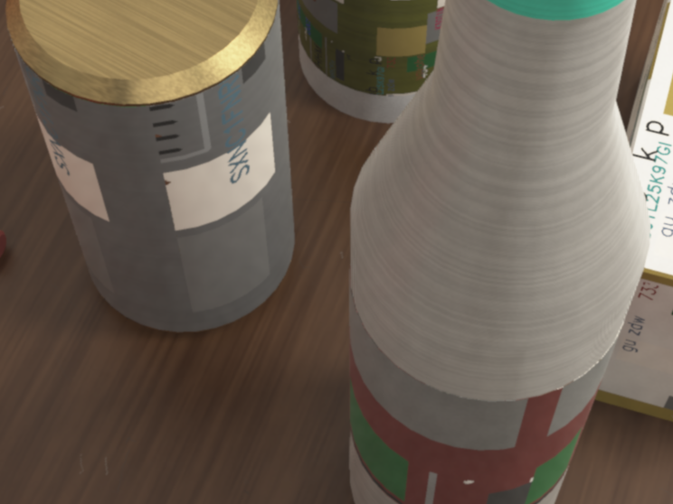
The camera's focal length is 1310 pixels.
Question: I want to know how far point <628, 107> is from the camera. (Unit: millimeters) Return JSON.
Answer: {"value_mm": 448}

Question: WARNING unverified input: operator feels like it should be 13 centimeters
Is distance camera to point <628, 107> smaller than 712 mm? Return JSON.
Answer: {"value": true}

